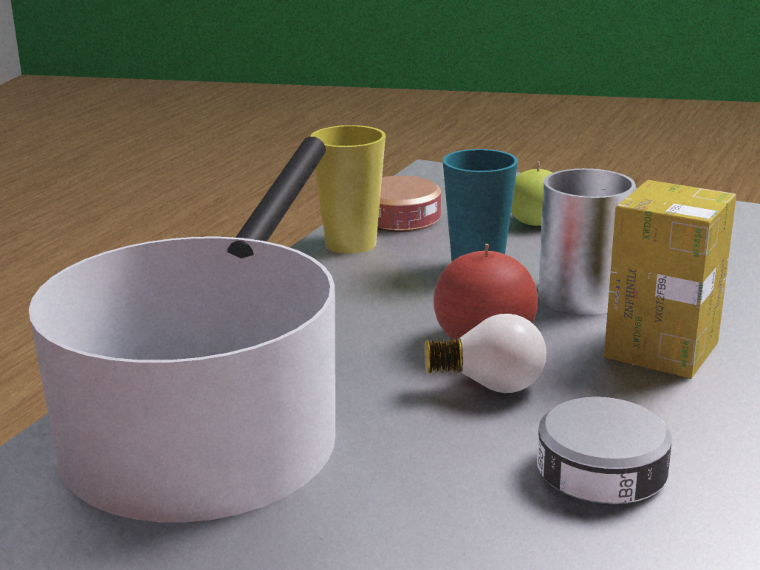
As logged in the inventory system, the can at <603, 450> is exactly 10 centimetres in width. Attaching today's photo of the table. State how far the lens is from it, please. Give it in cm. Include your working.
Real span = 10.0 cm (as stated)
Endpoints: (538, 446), (670, 455)
Span in the image = sqrt((670 - 538)**2 + (455 - 446)**2) = 132 px
Focal length ~ 1130 px
Distance = focal length * real span / span in the image = 1130 * 10.0 / 132 = 85.6 cm
